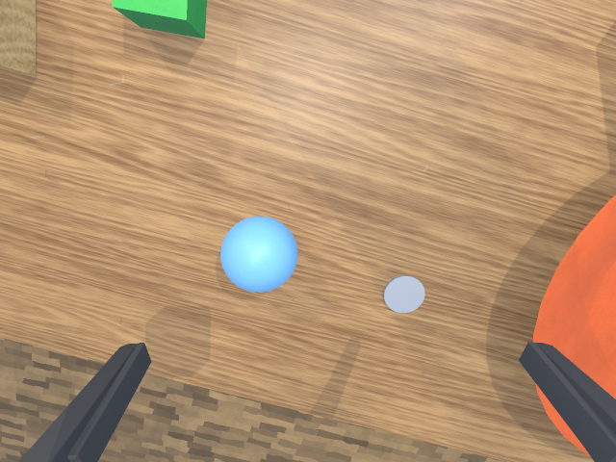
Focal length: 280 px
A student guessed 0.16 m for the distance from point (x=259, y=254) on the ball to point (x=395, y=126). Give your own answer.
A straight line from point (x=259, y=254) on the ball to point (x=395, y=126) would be 0.097 m long.
